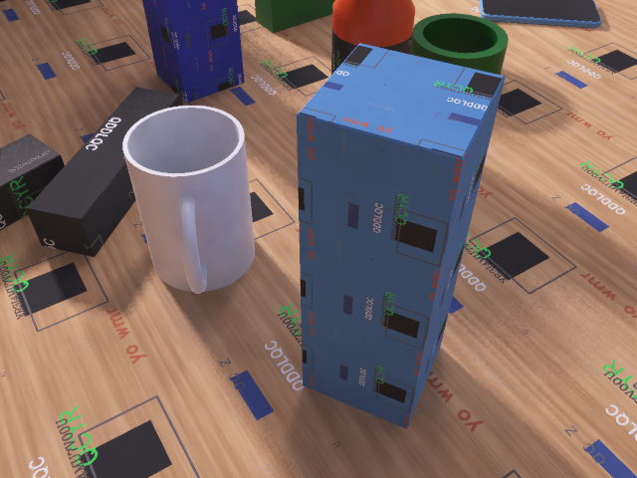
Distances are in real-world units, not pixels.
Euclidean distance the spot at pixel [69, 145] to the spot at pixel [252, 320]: 10.9 in.
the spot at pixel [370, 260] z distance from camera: 11.9 in.
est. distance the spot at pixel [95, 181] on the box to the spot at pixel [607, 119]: 19.1 in.
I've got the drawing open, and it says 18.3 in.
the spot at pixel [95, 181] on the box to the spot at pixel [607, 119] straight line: 18.3 in.
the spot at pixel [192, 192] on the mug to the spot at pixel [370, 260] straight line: 5.6 in.
